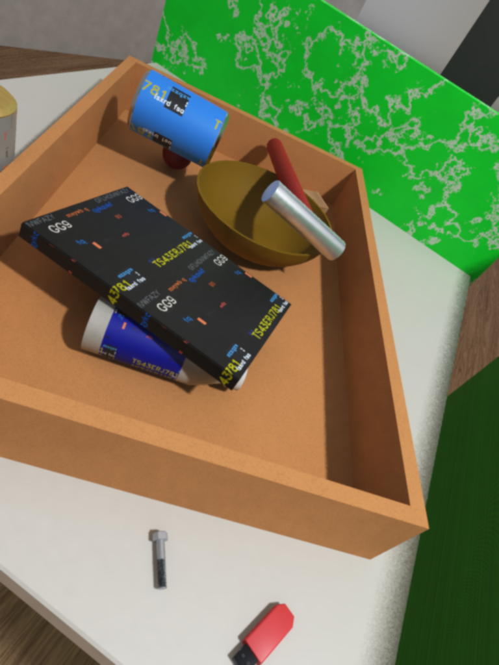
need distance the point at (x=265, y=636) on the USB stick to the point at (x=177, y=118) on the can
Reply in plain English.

The 3D distance between the point at (x=265, y=636) on the USB stick and the point at (x=177, y=118) on the can comes to 525 mm.

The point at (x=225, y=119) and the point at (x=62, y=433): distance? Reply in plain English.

The straight-line distance between the point at (x=225, y=119) and the point at (x=62, y=433) is 432 mm.

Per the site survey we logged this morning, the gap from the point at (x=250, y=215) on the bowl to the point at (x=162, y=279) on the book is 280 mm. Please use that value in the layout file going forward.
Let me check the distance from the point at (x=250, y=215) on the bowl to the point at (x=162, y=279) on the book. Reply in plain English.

The straight-line distance between the point at (x=250, y=215) on the bowl and the point at (x=162, y=279) on the book is 280 mm.

